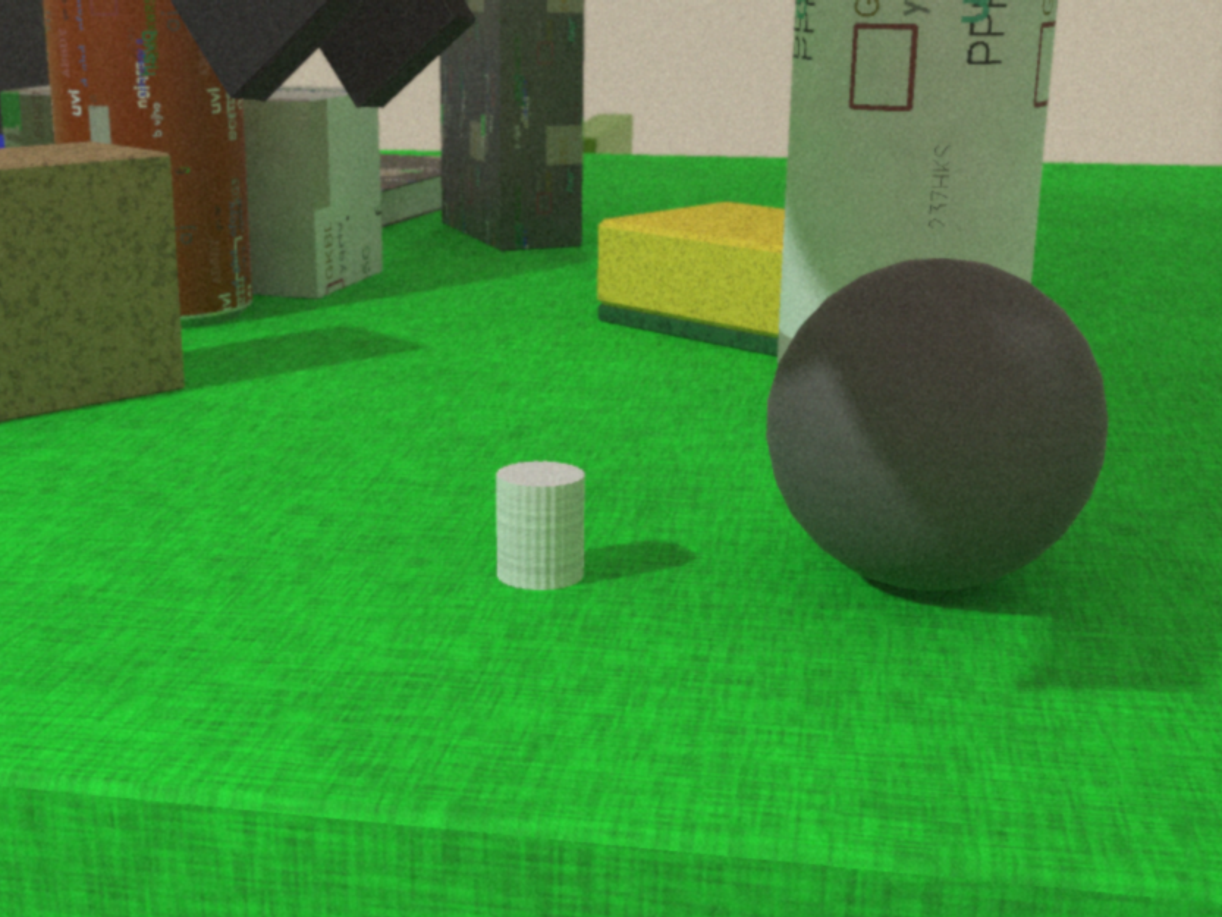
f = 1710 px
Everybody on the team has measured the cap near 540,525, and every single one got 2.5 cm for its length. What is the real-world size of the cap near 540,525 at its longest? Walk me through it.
True span = 2.5 cm (given)
No estimate is needed, so the answer is 2.5 cm.
